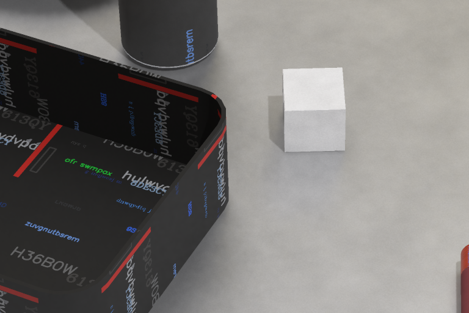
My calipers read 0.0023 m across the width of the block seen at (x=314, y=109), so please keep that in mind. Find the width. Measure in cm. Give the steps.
0.0023 m can't be right, so I'll go by the picture.
Depth ≈ 131.5 cm
Edges: (282, 110), (345, 109)
Span in the image = √((345 - 282)² + (110 - 109)²) = 63 px
Focal length ≈ 2090 px
Real span = depth · span in the image / focal length = 131.5 · 63 / 2090 = 4.0 cm
